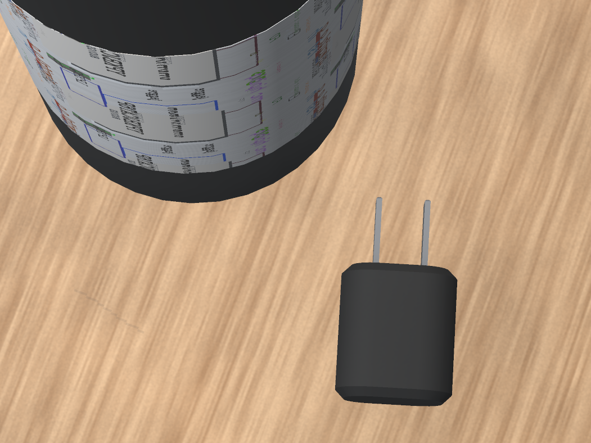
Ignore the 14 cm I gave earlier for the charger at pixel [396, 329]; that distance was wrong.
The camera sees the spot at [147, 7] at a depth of 40.4 cm.
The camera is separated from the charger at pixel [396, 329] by 56.3 cm.
